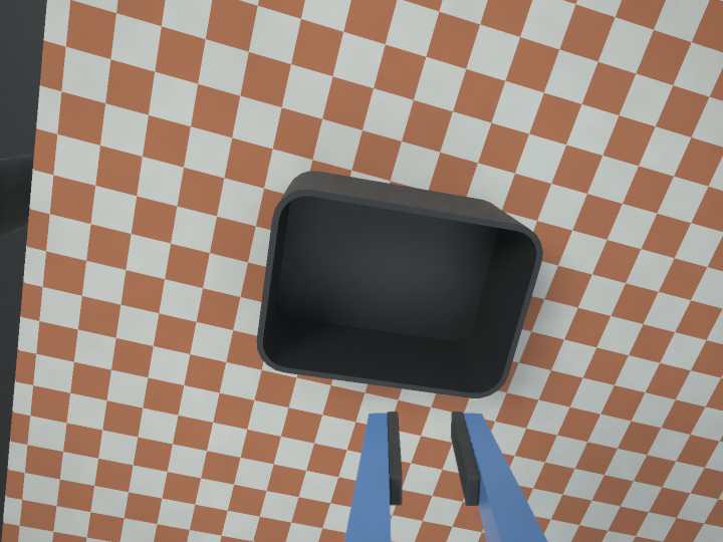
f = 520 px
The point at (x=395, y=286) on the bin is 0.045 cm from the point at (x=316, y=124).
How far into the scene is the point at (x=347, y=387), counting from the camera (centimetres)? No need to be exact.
33 cm
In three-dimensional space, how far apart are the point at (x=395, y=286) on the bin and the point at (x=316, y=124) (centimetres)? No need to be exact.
0.045 cm can't be right. It looks like about 10 cm.
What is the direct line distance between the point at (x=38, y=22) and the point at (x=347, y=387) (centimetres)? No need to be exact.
111 cm
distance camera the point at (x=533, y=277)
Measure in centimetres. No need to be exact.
24 cm
